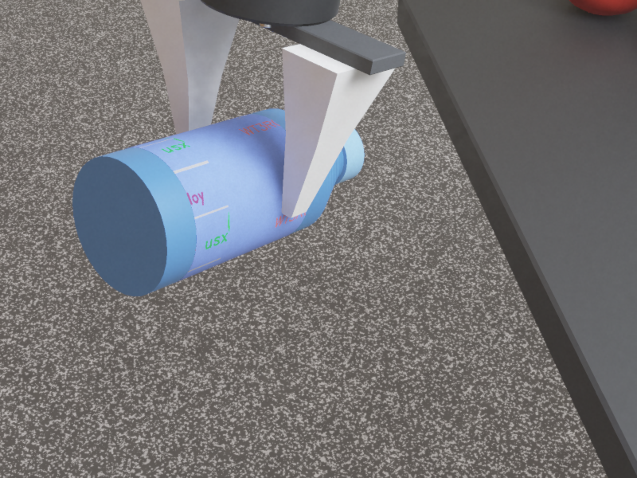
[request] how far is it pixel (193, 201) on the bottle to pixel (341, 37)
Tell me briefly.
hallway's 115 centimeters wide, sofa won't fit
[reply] Close to 8.4 centimeters.
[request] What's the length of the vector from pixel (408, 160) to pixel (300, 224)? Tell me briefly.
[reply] Around 194.2 centimeters, point to point.
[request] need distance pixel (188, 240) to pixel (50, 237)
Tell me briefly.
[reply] It comes to 179.5 centimeters.
